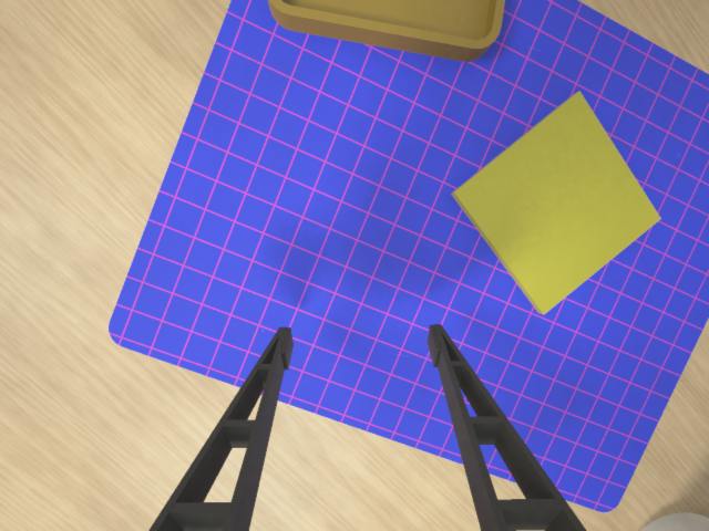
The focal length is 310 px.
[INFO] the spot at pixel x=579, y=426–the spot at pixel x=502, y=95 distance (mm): 214
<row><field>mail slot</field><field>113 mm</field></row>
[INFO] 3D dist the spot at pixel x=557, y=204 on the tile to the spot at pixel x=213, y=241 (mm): 199
